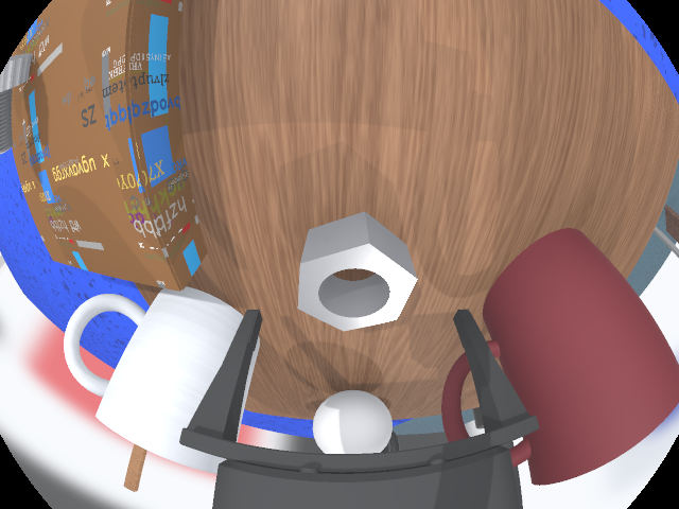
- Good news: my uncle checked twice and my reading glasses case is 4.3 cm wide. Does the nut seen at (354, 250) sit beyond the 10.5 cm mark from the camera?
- No.
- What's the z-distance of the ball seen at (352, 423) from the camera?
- 14.1 cm.
